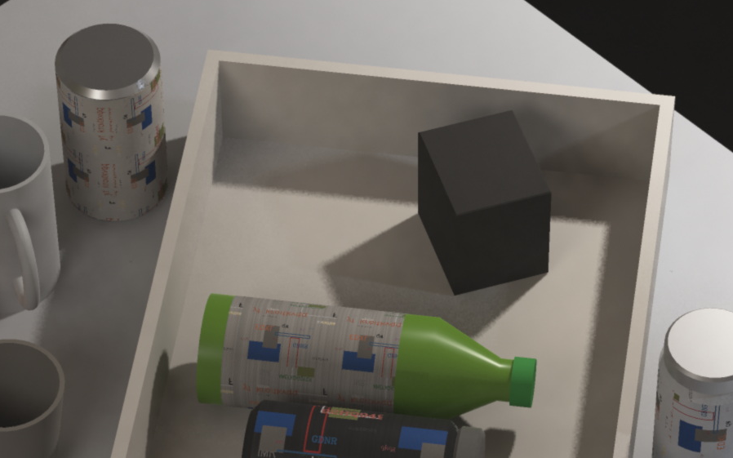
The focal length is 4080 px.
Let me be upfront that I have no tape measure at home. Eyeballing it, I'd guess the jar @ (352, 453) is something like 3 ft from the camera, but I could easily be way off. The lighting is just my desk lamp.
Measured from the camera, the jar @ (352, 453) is 8 ft away.
